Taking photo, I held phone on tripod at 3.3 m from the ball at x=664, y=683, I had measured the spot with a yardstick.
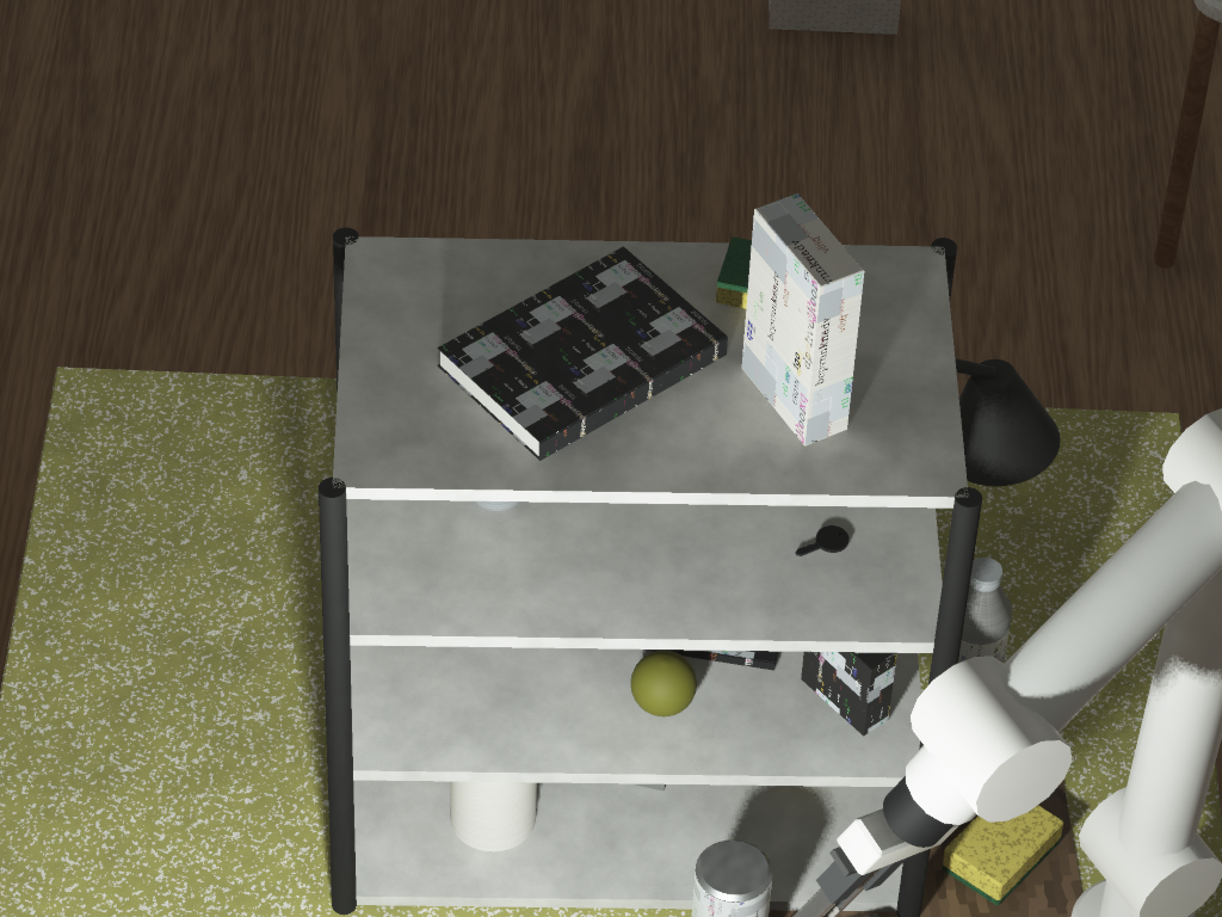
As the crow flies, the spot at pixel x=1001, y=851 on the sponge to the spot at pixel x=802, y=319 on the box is 0.67 m.
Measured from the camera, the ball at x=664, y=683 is 3.3 m away.
